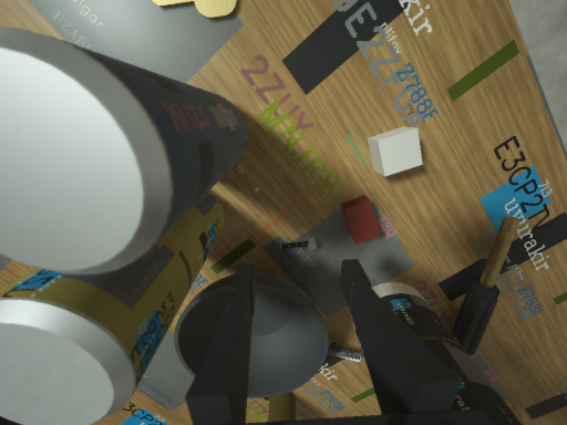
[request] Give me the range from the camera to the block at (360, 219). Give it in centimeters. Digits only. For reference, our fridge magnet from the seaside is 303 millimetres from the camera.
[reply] 18.4
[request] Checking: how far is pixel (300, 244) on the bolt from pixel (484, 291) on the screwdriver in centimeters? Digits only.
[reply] 15.7
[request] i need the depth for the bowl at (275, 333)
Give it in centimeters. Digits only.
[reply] 23.5
